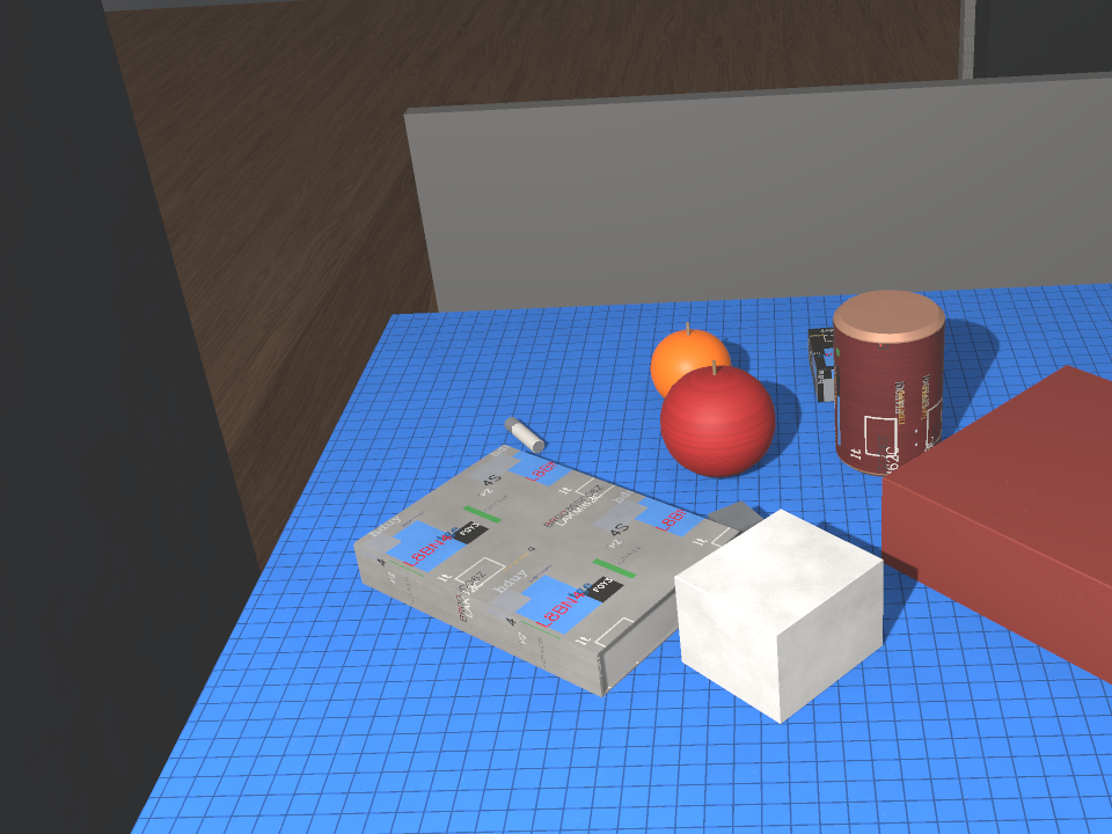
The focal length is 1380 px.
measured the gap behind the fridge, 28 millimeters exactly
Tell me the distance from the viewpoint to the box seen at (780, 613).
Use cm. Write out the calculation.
Physical span ≈ 11.5 cm
Endpoints: (698, 672), (860, 548)
Span in the image = sqrt((860 - 698)^2 + (672 - 548)^2) = 204 px
Depth = focal length * physical span / span in the image = 1380 * 11.5 / 204 = 77.8 cm
